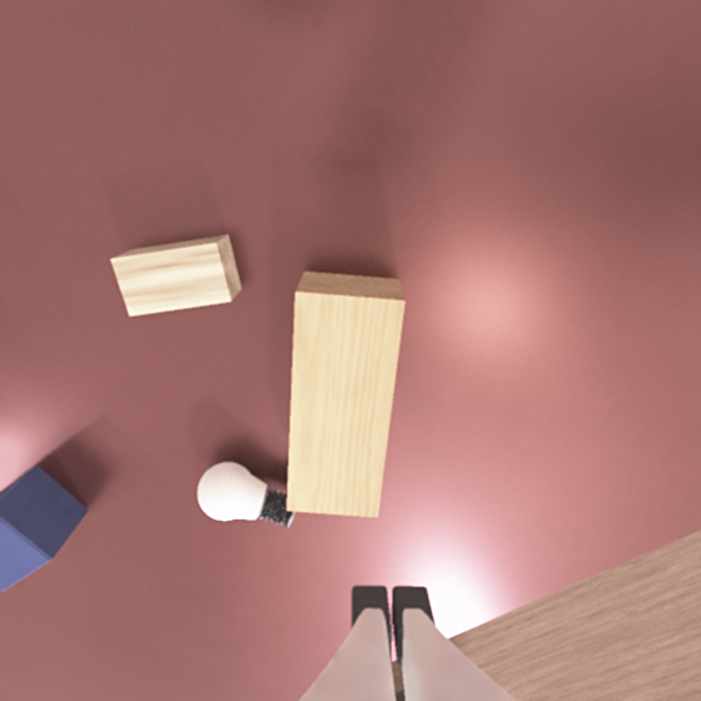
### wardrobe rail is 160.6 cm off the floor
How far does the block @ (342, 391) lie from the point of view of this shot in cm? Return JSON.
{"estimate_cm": 20}

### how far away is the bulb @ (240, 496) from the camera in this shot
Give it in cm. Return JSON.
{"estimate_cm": 23.4}

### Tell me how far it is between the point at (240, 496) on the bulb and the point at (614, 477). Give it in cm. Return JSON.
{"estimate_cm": 18.8}

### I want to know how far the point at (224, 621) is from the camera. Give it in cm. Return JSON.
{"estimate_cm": 29.8}

